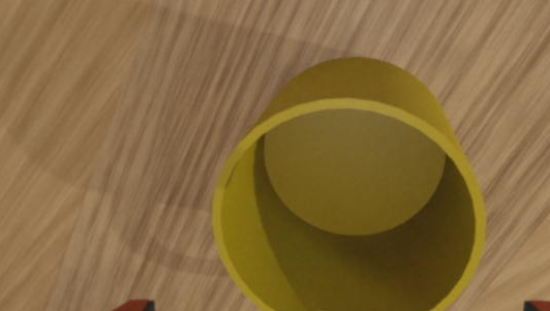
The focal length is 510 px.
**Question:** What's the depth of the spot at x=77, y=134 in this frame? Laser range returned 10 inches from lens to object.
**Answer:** 10 inches.

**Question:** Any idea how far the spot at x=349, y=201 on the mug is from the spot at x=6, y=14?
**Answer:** 7.1 inches.

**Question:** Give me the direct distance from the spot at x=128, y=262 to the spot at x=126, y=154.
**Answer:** 2.5 inches.

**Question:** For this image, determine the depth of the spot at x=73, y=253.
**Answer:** 11 inches.

